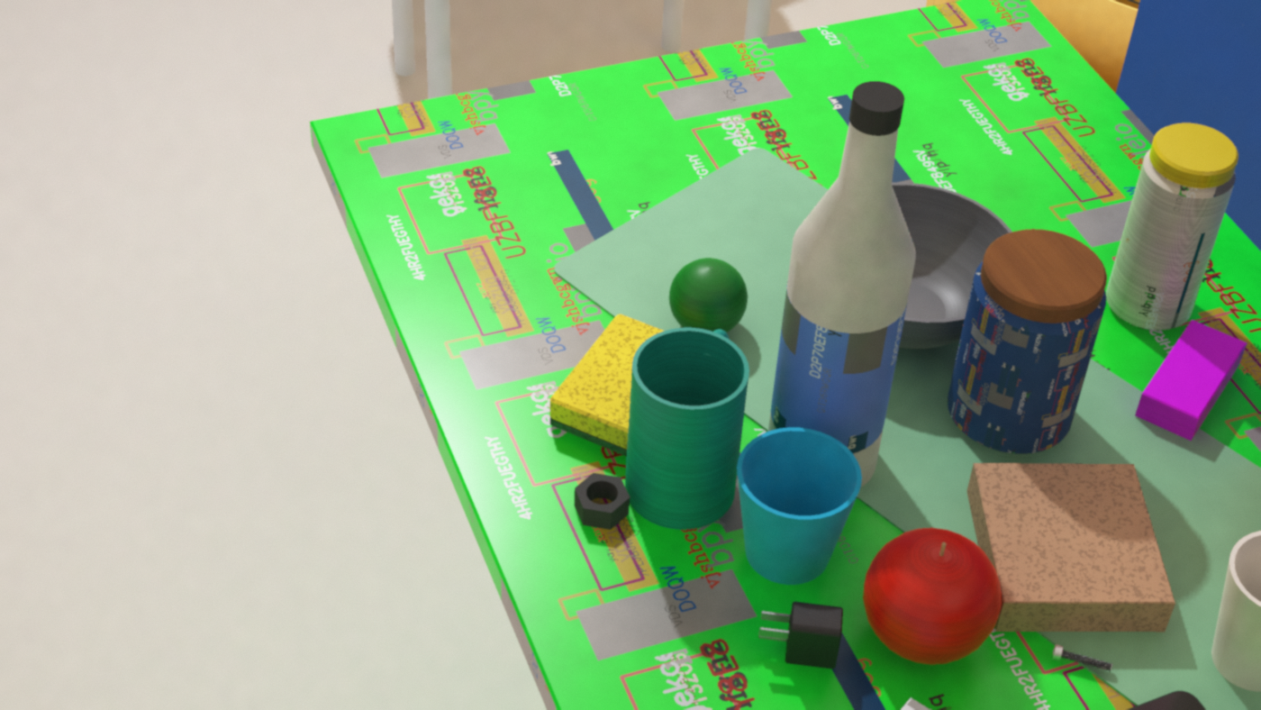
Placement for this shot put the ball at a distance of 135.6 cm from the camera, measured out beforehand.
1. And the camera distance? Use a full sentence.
The ball sits 135.6 cm from the camera.
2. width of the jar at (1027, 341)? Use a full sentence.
The true width of the jar at (1027, 341) is 8.5 cm.
